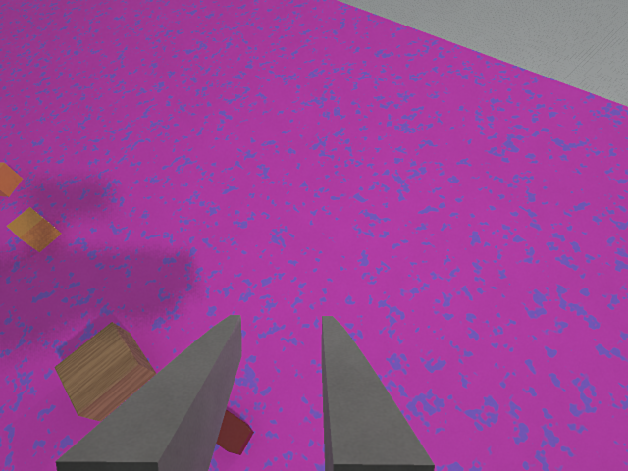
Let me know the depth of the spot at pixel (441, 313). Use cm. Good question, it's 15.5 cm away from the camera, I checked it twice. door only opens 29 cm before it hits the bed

15.5 cm.

